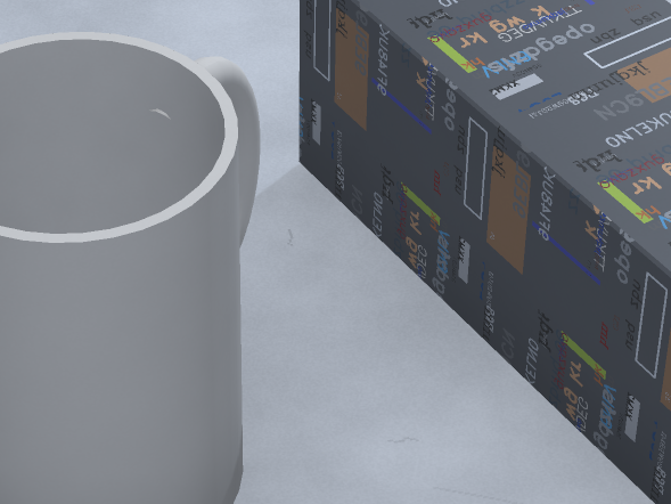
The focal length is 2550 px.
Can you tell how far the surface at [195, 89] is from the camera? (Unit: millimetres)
600
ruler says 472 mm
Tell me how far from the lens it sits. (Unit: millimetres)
472
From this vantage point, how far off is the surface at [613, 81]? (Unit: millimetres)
516
